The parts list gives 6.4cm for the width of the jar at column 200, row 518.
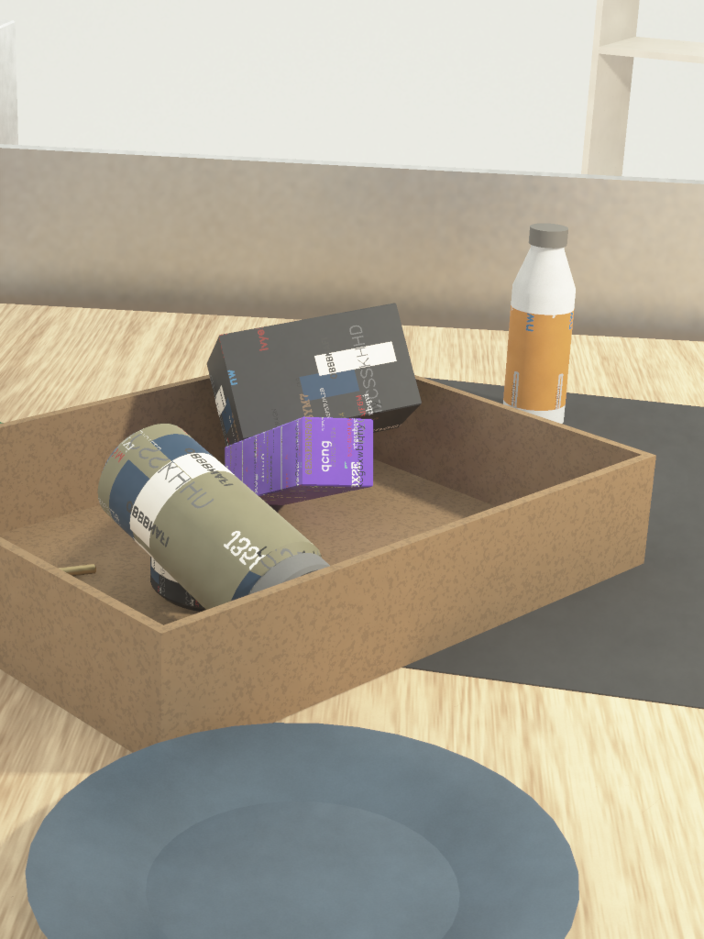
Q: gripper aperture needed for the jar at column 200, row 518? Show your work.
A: True span ≈ 6.4 cm (from the question)
No estimate is needed, so the answer is 6.4 cm.
